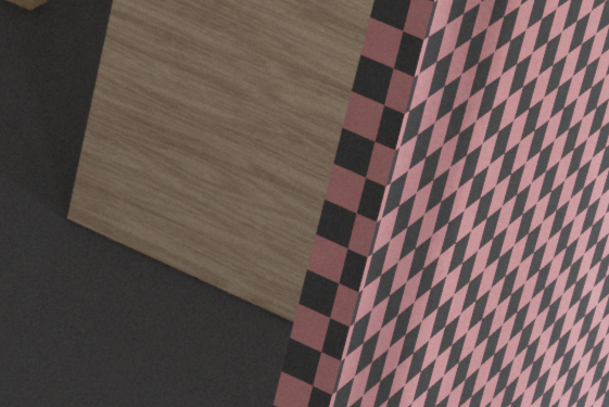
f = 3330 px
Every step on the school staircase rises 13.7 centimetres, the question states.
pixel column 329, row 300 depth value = 112.2 centimetres
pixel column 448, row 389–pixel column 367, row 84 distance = 20.6 centimetres
